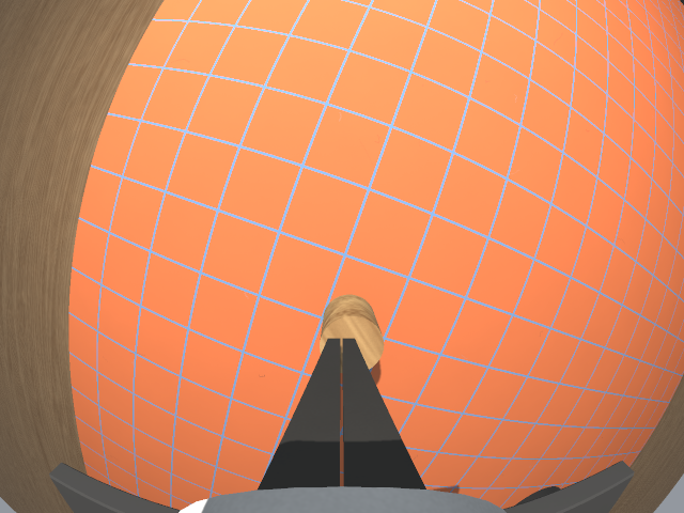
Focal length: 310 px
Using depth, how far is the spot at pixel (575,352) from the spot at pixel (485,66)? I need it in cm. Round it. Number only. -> 24
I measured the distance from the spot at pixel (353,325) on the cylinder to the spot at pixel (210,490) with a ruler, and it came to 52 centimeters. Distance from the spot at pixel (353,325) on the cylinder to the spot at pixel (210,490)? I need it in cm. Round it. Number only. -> 52
